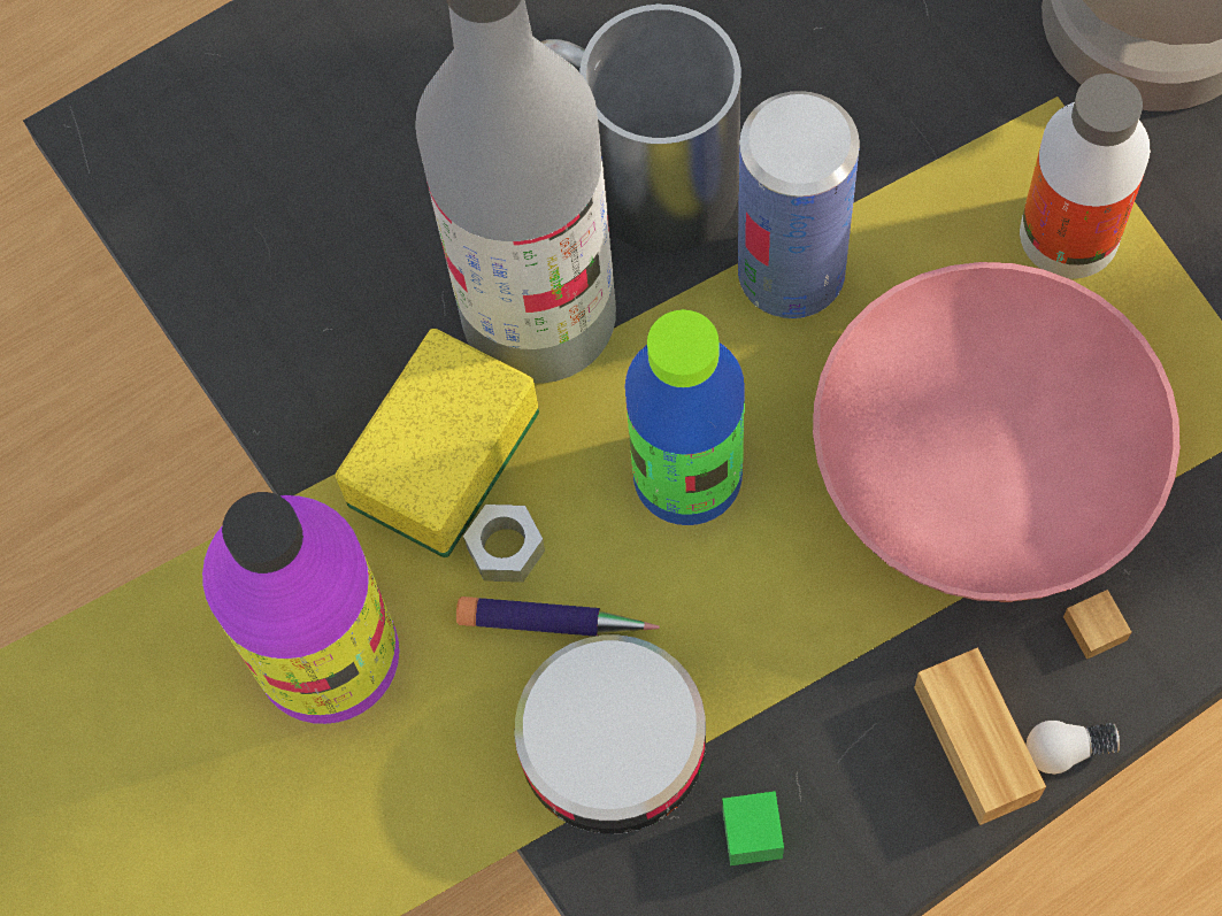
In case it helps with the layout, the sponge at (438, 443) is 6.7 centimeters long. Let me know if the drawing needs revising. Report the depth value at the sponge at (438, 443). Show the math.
Actual size = 6.7 cm (your figure)
Edge pixels: (385, 526), (491, 357)
Size in pixels = √((491 - 385)² + (526 - 357)²) = 199 px
Focal length ≈ 2330 px
Distance from the camera = focal length · actual size / size in pixels = 2330 · 6.7 / 199 = 78.4 cm
